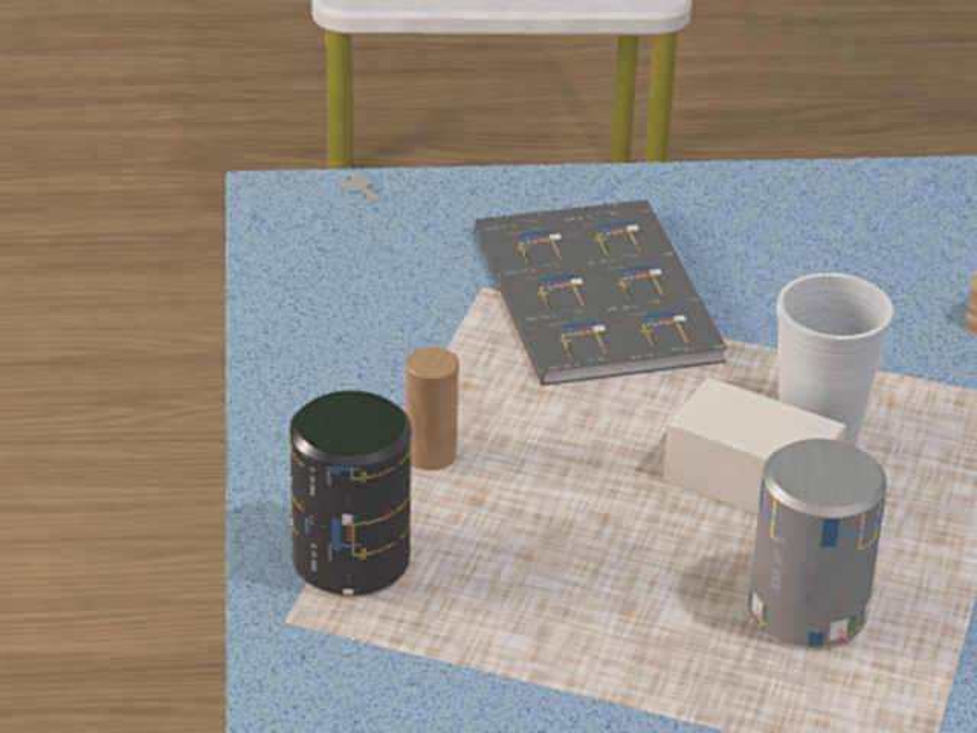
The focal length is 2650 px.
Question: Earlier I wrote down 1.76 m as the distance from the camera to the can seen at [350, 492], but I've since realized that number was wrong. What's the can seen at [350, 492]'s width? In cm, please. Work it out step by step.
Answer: Distance ~ 161.0 cm
Edge pixels: (290, 492), (409, 492)
Size in the image = 409 - 290 = 119 px
True size = distance * size in the image / focal length = 161.0 * 119 / 2650 = 7.2 cm
